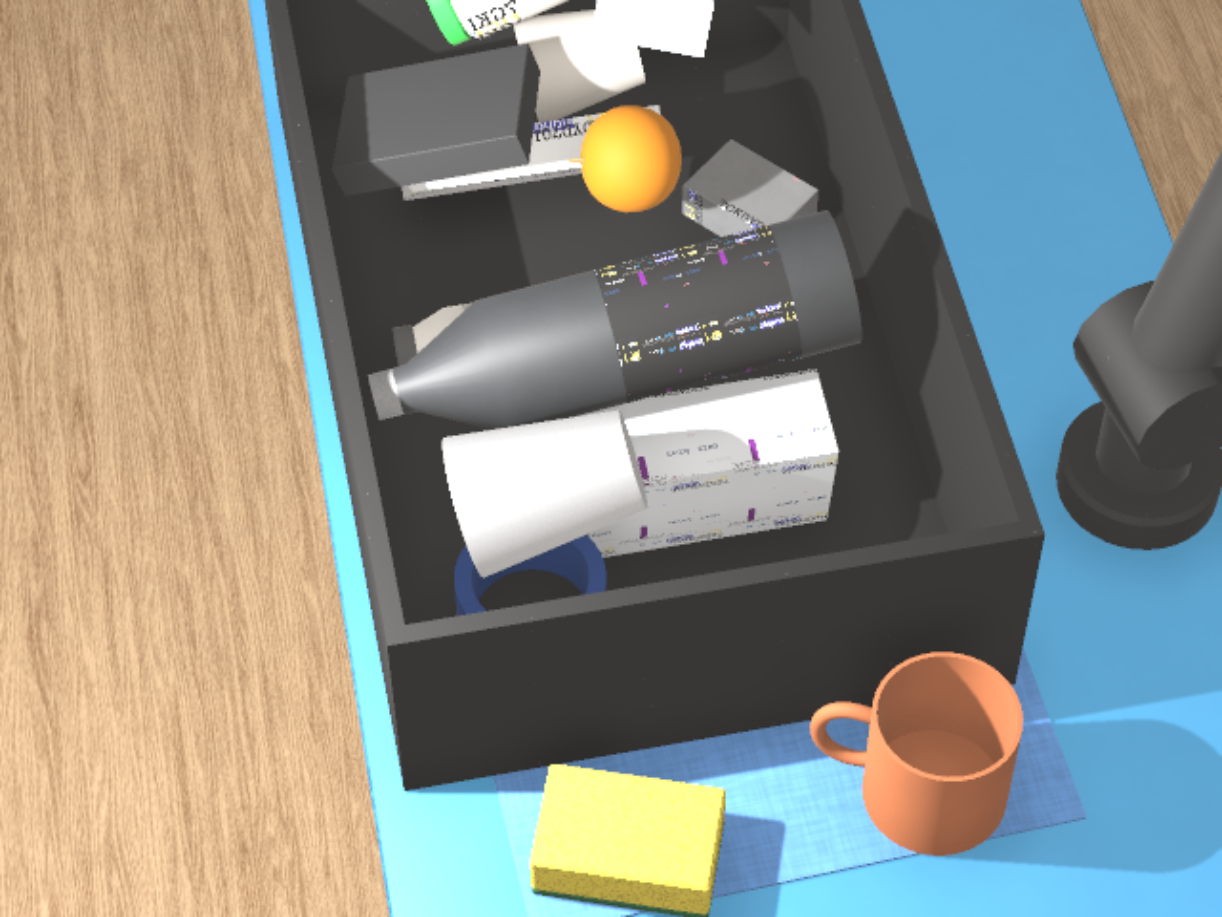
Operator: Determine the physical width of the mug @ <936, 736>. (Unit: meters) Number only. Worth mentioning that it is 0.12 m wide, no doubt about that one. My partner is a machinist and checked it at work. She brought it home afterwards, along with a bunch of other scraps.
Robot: 0.12
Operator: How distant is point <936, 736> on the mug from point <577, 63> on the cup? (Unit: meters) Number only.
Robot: 0.56
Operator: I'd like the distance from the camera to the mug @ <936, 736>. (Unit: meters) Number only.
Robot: 1.95
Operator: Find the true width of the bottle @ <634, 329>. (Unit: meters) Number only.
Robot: 0.09
